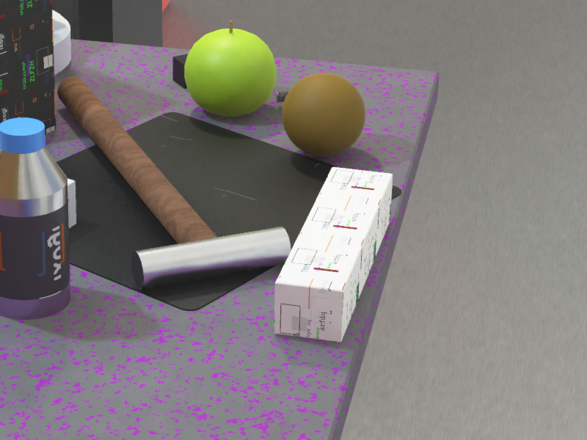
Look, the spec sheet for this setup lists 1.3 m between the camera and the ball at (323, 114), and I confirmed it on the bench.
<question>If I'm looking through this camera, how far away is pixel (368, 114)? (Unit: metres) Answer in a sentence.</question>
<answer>The camera is 1.41 m from pixel (368, 114).</answer>
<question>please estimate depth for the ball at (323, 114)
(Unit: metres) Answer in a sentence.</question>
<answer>It's 1.3 m away.</answer>
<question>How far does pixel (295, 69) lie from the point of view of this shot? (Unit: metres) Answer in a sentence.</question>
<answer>The depth is 1.48 m.</answer>
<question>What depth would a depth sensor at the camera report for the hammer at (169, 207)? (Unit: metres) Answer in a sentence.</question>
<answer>That's 1.21 m.</answer>
